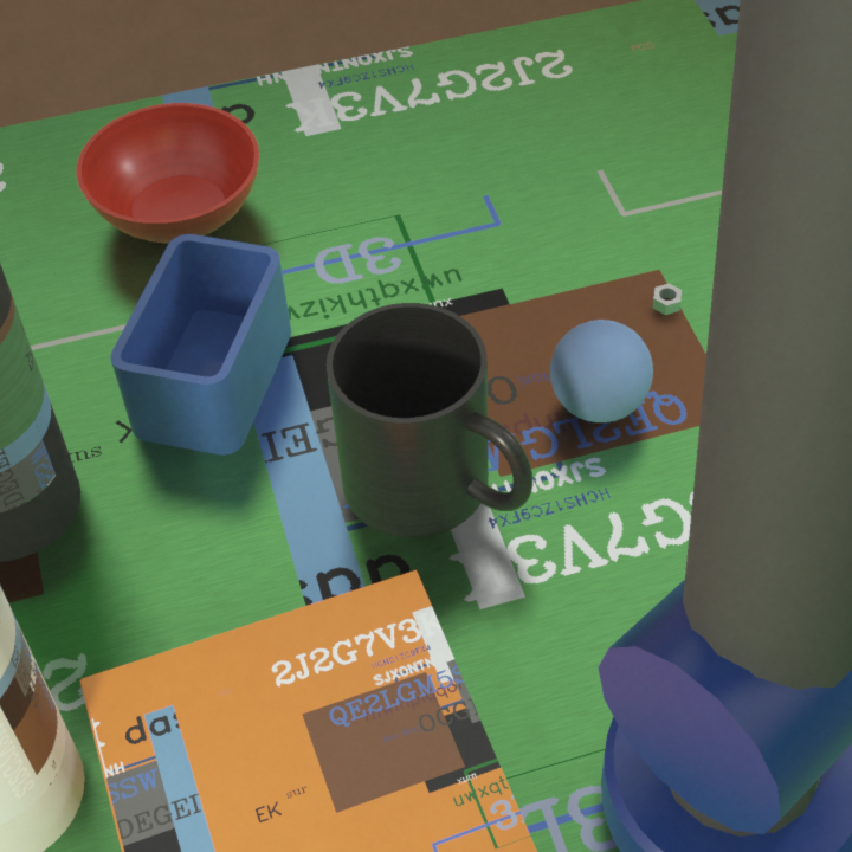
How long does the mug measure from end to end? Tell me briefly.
Roughly 12.2 cm.
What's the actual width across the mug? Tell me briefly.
Probably around 8.1 cm.
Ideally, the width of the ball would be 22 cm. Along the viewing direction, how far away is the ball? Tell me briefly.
80.1 cm.
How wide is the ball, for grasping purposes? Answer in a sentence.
I'd estimate 5.5 cm.
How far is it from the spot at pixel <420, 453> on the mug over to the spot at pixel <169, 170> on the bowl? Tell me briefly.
Estimated: 33.8 cm.
